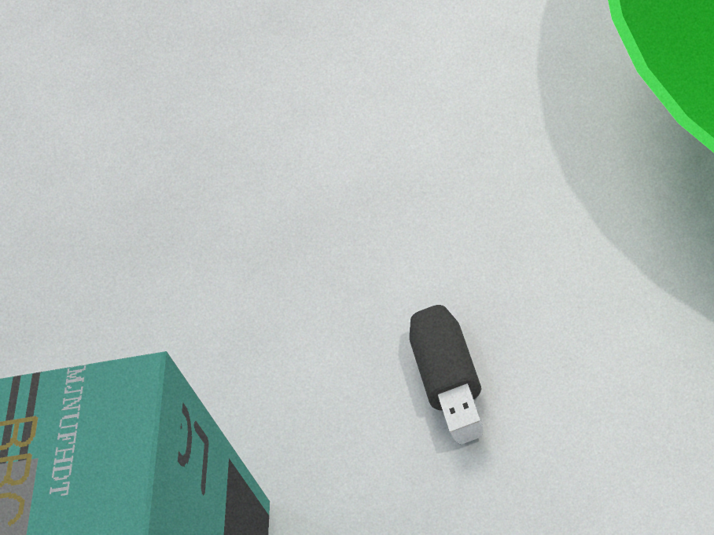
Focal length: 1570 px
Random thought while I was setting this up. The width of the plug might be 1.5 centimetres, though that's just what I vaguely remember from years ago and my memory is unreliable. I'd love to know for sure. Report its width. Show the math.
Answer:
Distance from the camera: about 39.9 cm
Edges: (423, 383), (474, 365)
Span in pixels = sqrt((474 - 423)^2 + (383 - 365)^2) = 54 px
Actual span = distance from the camera * span in pixels / focal length = 39.9 * 54 / 1570 = 1.4 cm
